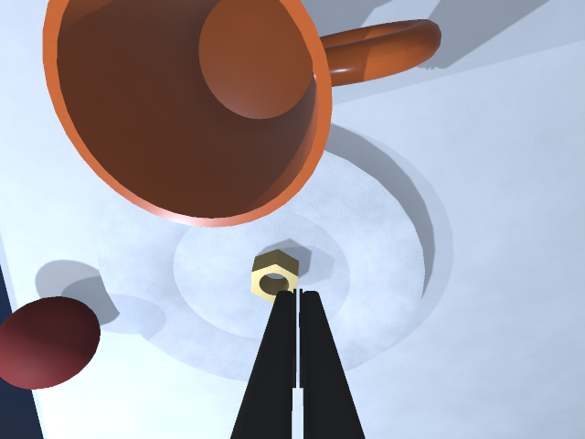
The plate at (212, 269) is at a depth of 0.24 m.
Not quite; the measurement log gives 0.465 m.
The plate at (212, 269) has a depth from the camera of 0.465 m.
